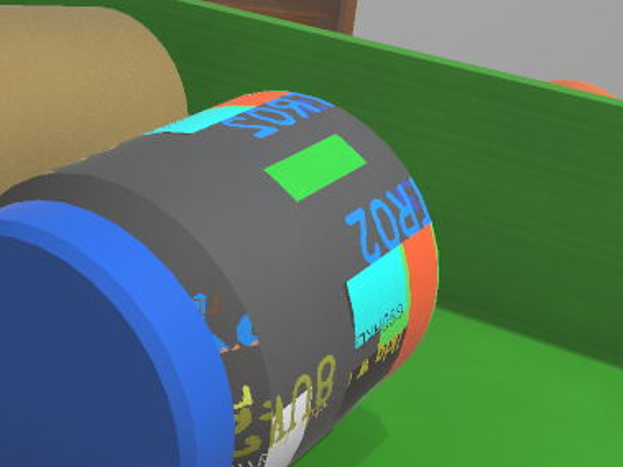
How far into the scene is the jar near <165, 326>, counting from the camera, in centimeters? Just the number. 19
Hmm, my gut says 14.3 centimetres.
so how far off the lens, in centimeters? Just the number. 19
